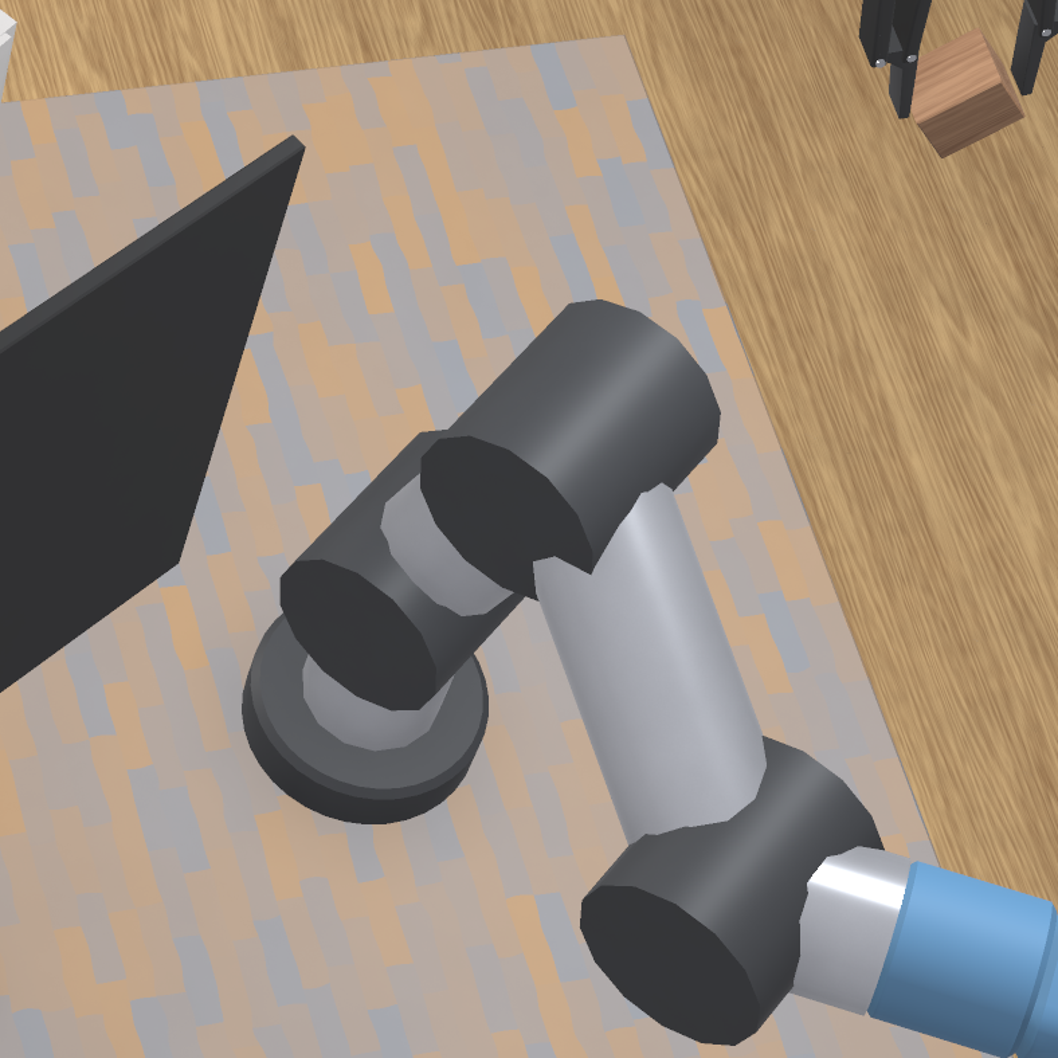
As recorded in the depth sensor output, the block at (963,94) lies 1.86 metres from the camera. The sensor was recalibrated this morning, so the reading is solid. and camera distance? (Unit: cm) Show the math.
Distance from the camera ~ 186.0 cm (your figure)
There's nothing to calculate: the depth is 186.0 cm.
